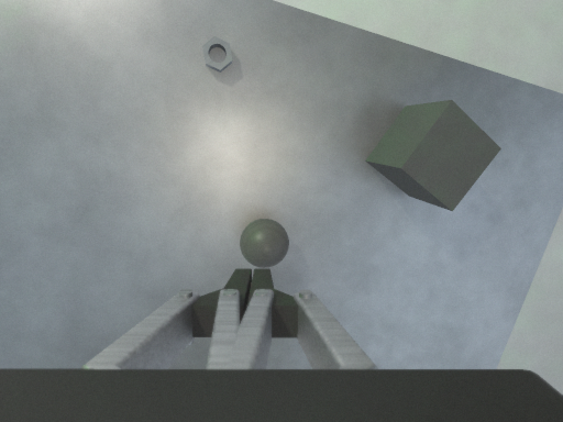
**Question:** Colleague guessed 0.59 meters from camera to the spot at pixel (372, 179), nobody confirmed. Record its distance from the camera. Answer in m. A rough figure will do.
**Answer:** 0.28 meters.

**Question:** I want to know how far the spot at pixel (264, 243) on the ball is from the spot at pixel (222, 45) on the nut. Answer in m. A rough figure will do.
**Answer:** 0.14 meters.

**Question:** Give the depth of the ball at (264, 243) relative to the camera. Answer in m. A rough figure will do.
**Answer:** 0.23 meters.

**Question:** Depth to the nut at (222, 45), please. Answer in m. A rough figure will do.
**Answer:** 0.22 meters.

